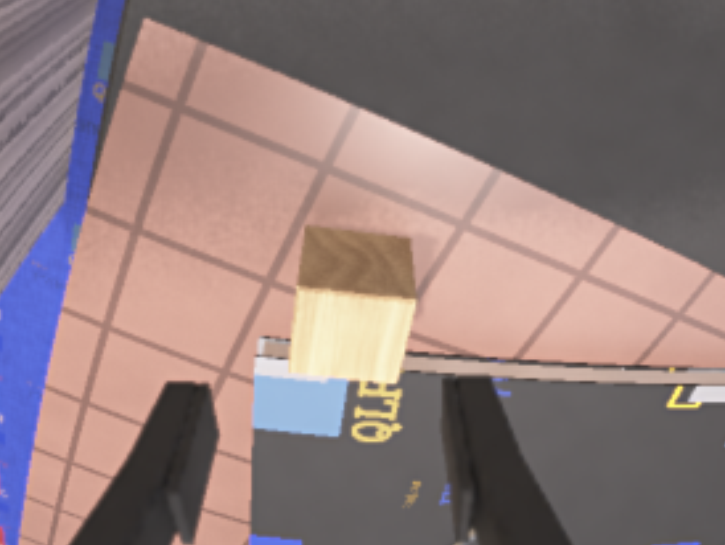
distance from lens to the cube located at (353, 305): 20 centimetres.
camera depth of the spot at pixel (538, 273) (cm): 24
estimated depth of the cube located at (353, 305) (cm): 20
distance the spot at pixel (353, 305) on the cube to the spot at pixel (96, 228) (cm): 10
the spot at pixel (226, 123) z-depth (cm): 20
